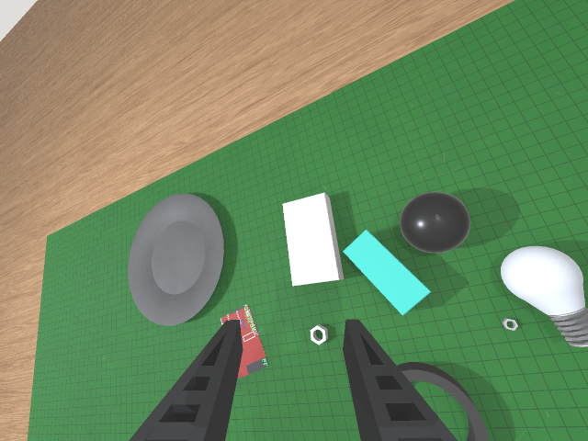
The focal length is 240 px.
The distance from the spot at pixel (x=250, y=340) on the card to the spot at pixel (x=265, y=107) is 124.6 cm.
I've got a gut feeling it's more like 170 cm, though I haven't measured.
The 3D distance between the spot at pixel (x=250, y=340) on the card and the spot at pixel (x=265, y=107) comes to 124.6 cm.
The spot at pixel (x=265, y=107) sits 130.8 cm from the camera.
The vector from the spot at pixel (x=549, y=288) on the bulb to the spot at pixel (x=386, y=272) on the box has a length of 12.5 cm.
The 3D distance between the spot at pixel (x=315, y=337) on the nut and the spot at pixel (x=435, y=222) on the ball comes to 19.5 cm.
